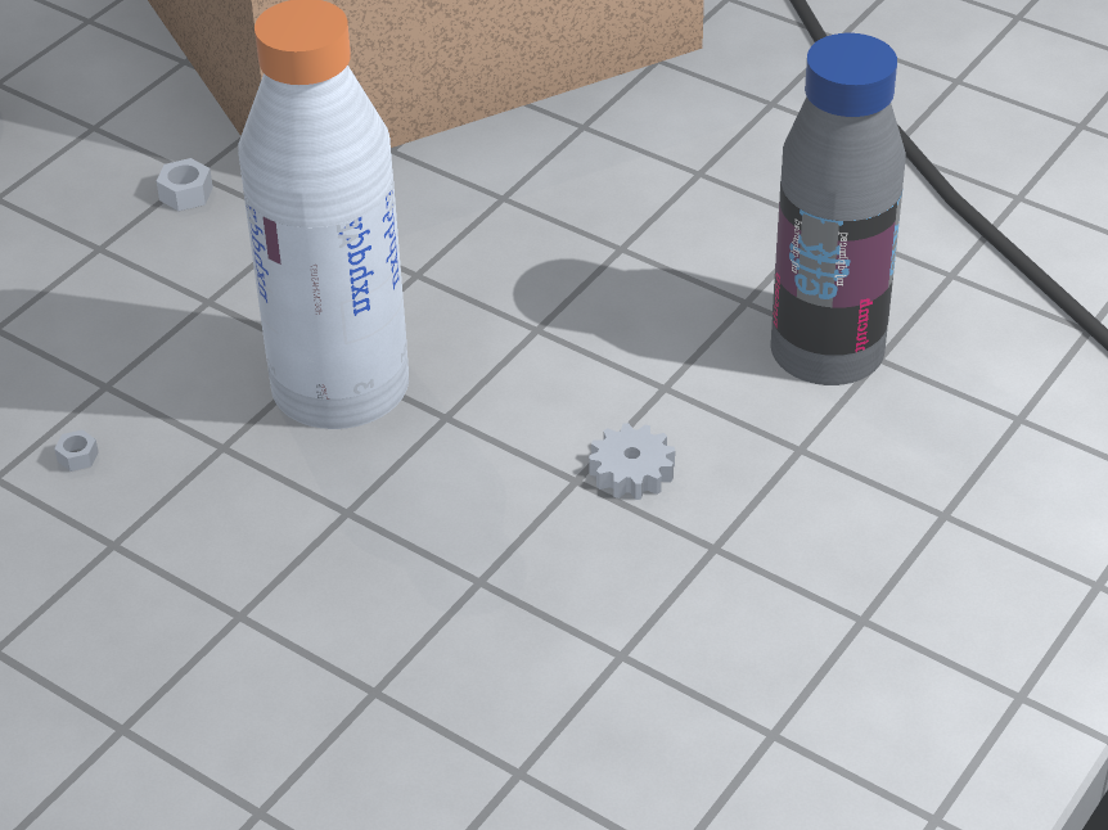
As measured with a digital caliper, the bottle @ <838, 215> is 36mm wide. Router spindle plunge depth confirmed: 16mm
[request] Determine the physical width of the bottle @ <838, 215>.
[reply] The width across the bottle @ <838, 215> works out to 36mm.
